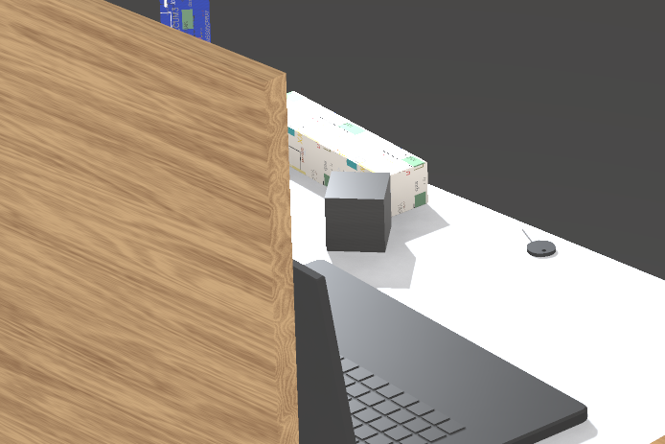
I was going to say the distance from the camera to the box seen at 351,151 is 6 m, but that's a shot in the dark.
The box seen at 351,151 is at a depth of 4.4 m.
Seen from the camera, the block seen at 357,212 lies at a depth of 4.3 m.
